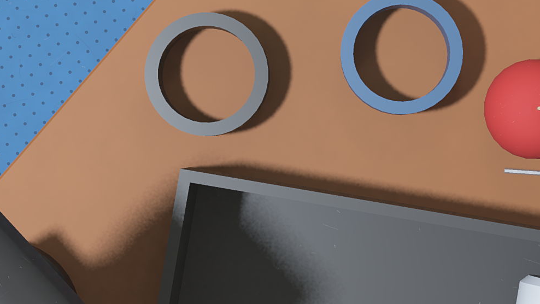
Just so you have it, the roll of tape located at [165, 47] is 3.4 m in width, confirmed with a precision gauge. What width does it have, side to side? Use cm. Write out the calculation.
3.4 m can't be right, so I'll go by the picture.
Depth ≈ 177.3 cm
Opposite edges: (145, 74), (269, 74)
Size in the image = 269 - 145 = 124 px
Focal length ≈ 2270 px
Real size = depth · size in the image / focal length = 177.3 · 124 / 2270 = 9.7 cm
